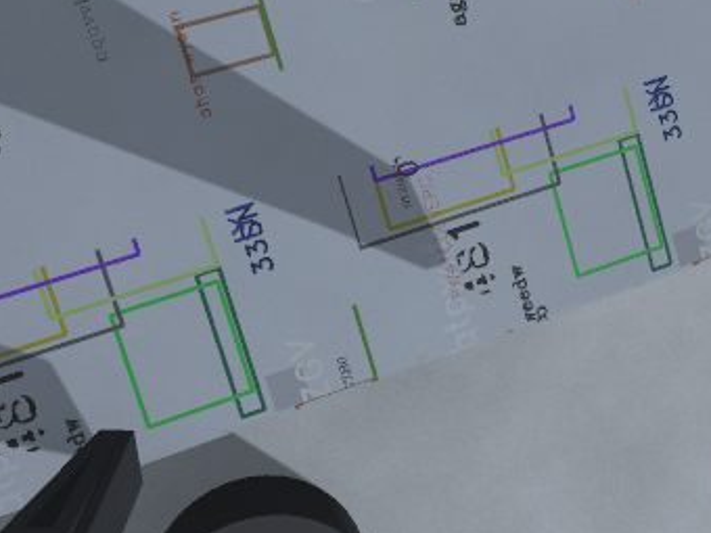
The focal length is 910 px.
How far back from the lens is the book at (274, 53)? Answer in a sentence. The book at (274, 53) sits about 14.1 centimeters away.
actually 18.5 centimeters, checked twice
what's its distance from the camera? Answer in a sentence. The depth is 18.5 centimeters.
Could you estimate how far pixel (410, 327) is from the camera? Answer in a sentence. That's 19.7 centimeters.
